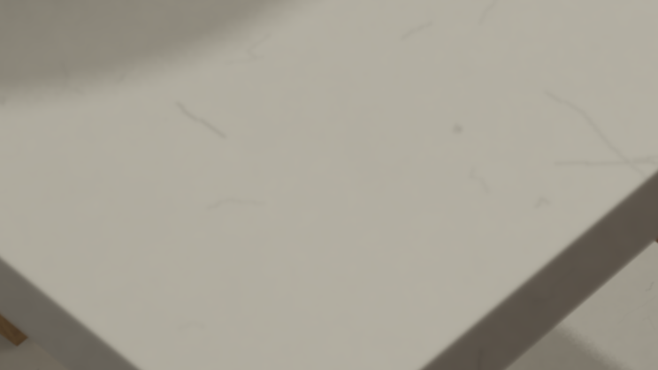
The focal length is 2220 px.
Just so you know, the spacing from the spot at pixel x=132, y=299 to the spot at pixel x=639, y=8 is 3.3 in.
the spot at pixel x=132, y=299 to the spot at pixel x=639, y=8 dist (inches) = 3.3
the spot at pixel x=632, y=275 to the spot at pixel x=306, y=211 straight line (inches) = 12.4
